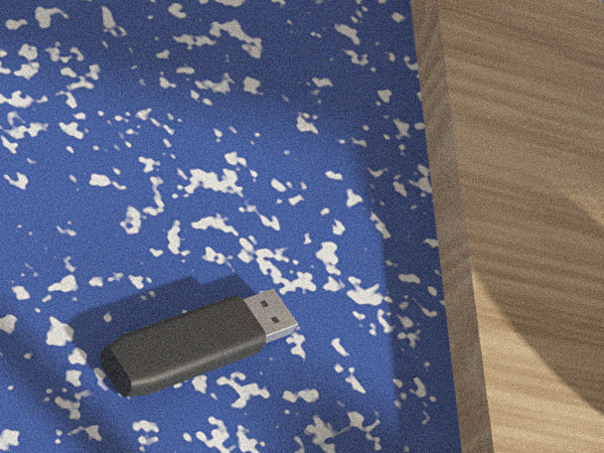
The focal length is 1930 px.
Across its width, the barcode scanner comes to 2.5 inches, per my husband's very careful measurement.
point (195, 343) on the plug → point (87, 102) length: 3.3 inches
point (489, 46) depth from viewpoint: 22.9 inches
